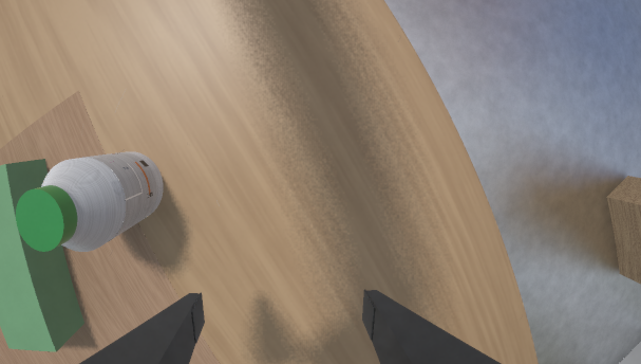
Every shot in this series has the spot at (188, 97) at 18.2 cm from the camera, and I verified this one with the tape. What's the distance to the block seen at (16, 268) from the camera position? 14.4 cm
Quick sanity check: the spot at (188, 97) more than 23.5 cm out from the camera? nope
